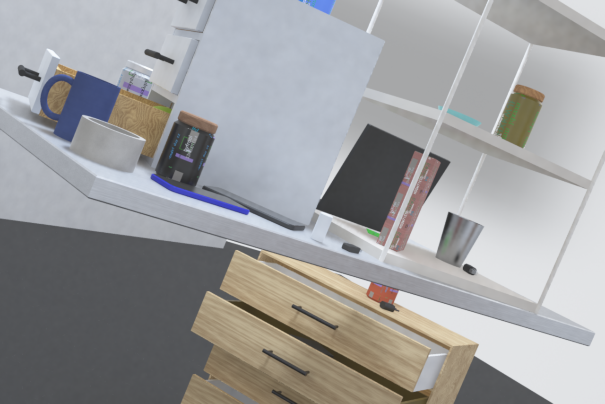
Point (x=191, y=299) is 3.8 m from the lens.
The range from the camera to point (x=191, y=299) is 3.8 m.
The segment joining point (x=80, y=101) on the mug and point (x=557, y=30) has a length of 0.66 m.
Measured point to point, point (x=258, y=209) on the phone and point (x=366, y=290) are 1.18 m apart.
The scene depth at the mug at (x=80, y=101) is 1.06 m.
